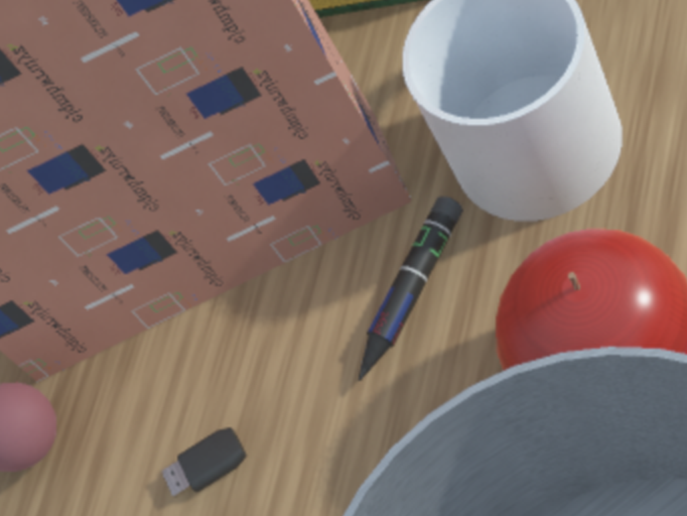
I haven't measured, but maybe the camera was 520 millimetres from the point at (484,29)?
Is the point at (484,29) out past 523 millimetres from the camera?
Yes
